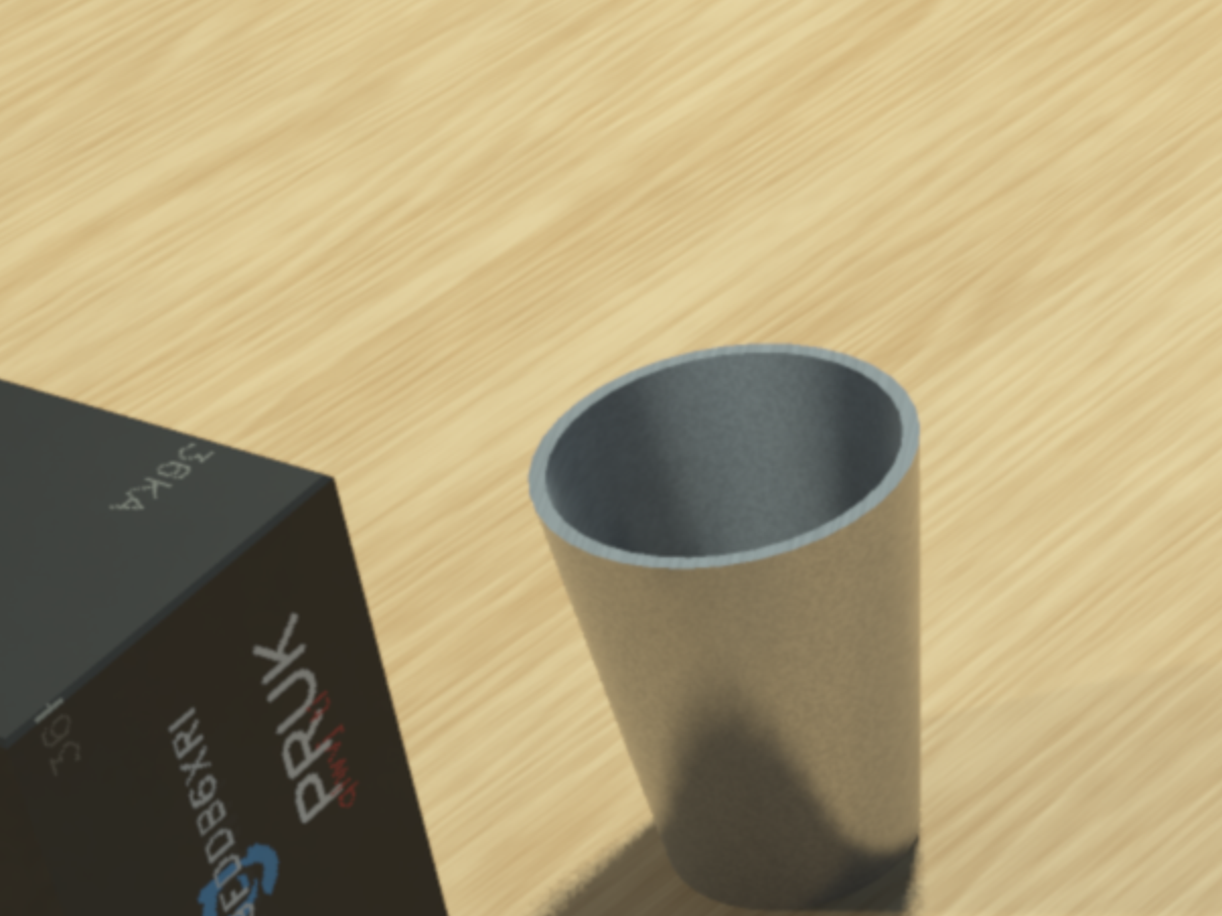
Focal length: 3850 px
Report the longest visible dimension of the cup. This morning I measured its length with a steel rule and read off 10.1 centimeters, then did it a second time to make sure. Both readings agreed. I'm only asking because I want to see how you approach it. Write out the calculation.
True size ≈ 10.1 cm, as given
Answer: 10.1 cm
